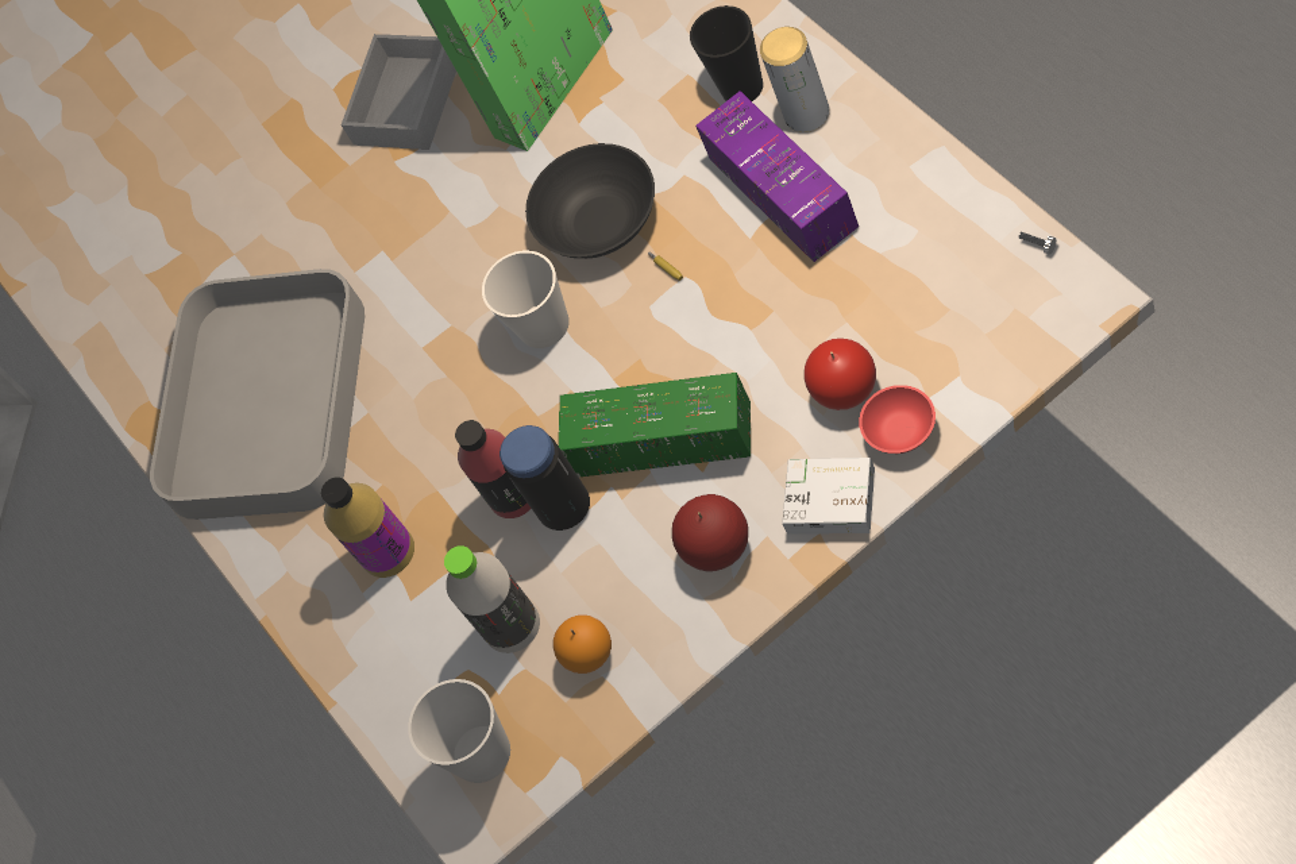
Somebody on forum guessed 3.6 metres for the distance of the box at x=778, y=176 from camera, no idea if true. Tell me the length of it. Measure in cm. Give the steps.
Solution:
Distance ≈ 249.1 cm
Opposite edges: (713, 112), (842, 238)
Size in the image = √((842 - 713)² + (238 - 112)²) = 180 px
Focal length ≈ 2250 px
Physical size = distance · size in the image / focal length = 249.1 · 180 / 2250 = 19.9 cm
